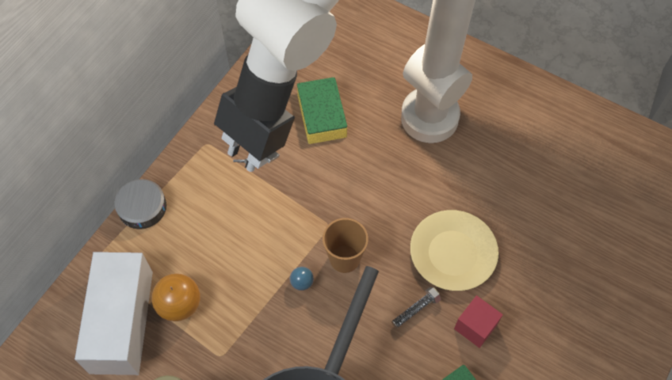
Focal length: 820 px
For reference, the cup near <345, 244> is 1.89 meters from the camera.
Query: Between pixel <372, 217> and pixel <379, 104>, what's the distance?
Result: Approx. 0.32 meters
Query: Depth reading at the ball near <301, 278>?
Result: Approx. 1.81 meters
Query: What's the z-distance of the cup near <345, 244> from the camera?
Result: 1.89 meters
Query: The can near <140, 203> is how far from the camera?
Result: Approx. 1.9 meters
